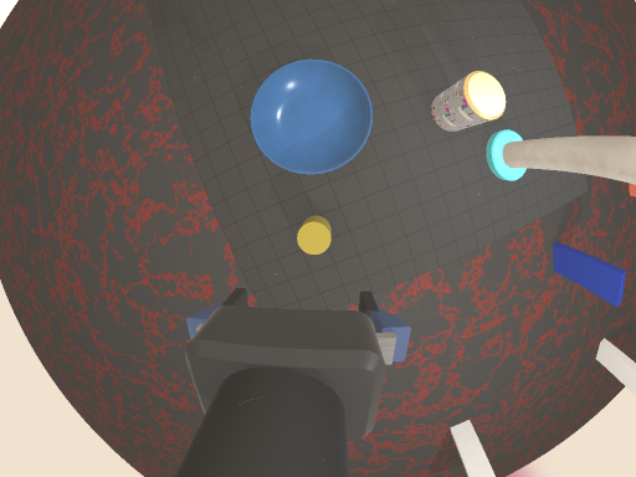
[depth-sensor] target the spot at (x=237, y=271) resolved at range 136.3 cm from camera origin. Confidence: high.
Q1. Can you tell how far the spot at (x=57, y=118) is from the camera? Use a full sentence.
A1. Relative to the camera, the spot at (x=57, y=118) sits at a depth of 116.7 cm.

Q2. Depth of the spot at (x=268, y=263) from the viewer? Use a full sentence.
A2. The scene depth at the spot at (x=268, y=263) is 47.5 cm.

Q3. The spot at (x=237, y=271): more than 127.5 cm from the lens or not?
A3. yep

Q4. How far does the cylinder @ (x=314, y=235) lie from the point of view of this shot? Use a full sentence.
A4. The distance between the lens and the cylinder @ (x=314, y=235) is 39.4 cm.

